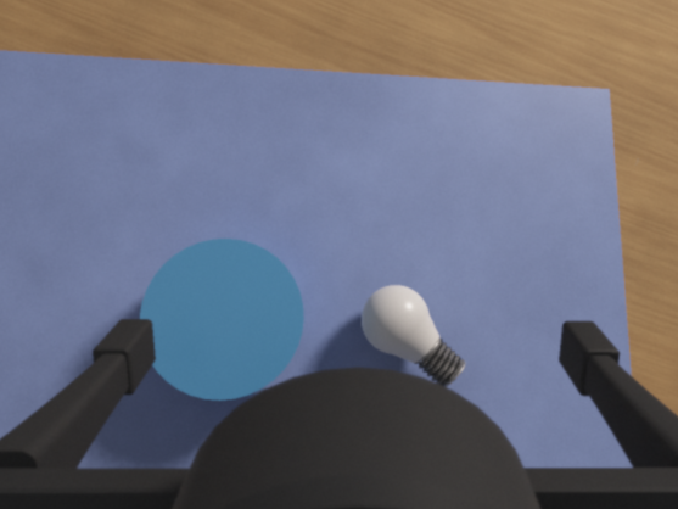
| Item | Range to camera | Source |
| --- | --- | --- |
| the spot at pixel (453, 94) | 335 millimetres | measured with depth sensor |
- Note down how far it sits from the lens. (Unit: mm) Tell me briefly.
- Based on your figure, 335 millimetres.
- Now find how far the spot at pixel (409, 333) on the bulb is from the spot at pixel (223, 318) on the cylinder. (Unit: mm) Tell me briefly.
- Straight line: 83 millimetres.
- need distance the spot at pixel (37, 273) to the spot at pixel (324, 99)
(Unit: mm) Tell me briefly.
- I get 163 millimetres.
